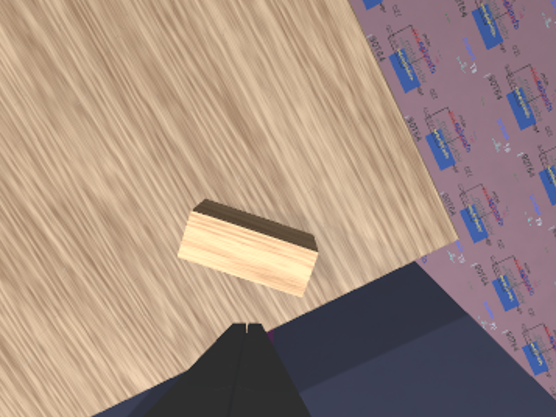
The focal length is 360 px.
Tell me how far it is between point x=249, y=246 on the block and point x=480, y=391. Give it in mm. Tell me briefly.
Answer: About 274 millimetres.
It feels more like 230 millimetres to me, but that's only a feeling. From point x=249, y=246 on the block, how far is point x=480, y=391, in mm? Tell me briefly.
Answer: Straight line: 274 millimetres.
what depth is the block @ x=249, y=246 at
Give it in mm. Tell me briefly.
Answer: Maybe 253 millimetres.
